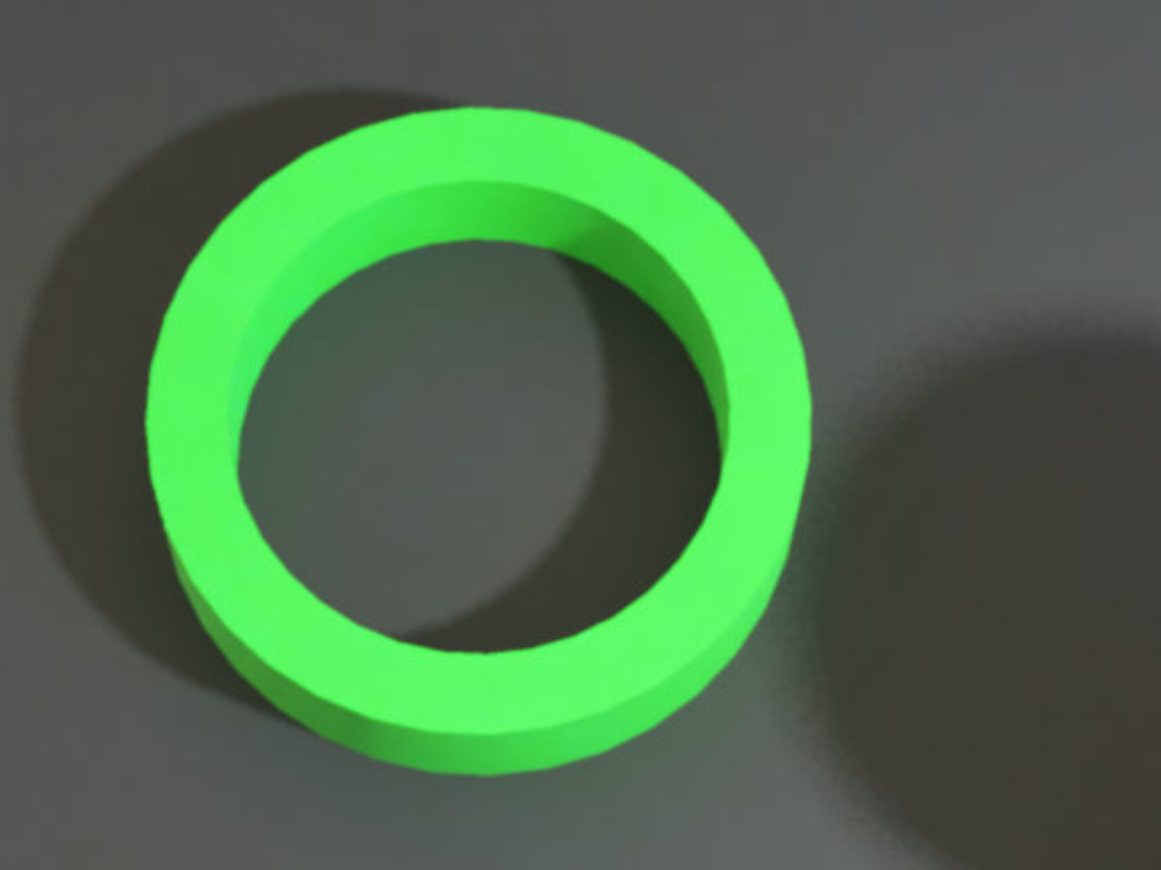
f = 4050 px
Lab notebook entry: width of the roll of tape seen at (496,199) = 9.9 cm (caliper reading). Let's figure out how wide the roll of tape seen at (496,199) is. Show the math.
Physical size ≈ 9.9 cm (as stated)
Answer: 9.9 cm
